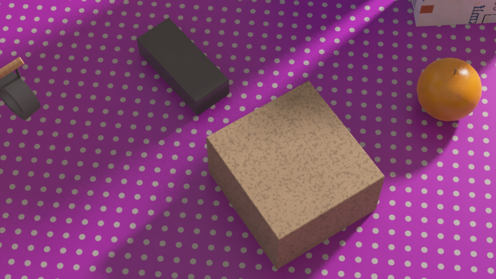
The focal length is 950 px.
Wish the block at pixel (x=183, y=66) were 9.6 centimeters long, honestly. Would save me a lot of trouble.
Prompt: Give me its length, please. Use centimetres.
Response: 12.3

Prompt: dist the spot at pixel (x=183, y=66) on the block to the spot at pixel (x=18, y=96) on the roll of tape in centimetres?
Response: 25.5

